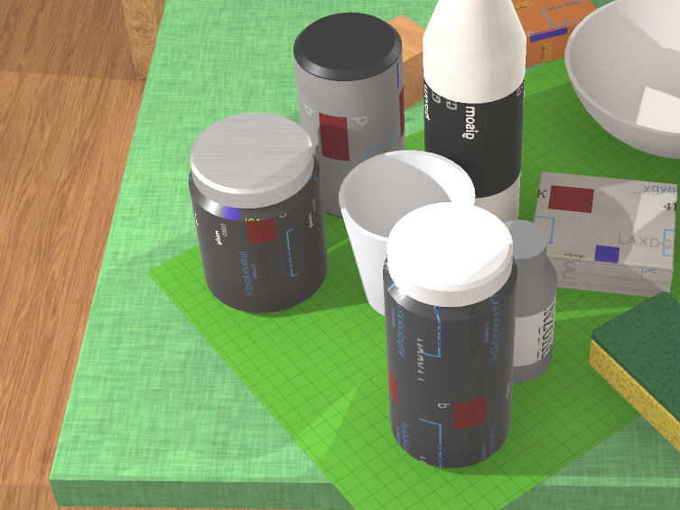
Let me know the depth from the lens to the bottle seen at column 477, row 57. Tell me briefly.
79 cm.
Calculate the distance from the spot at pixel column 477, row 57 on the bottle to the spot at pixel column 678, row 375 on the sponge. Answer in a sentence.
It comes to 21 cm.
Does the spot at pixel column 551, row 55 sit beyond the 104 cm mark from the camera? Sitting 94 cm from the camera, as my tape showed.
no
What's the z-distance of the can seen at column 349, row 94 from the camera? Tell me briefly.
77 cm.
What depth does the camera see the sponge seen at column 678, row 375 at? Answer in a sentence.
The depth is 72 cm.
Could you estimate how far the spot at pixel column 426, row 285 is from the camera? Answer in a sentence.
It's 62 cm away.
